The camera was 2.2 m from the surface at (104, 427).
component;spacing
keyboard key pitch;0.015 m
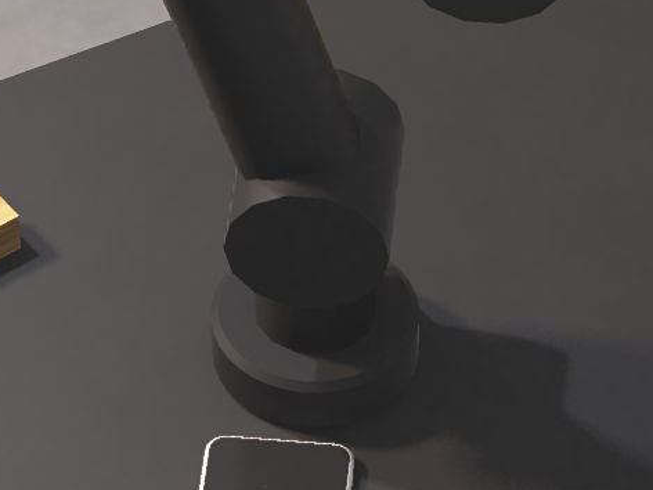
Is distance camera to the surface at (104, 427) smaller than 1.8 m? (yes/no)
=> No.
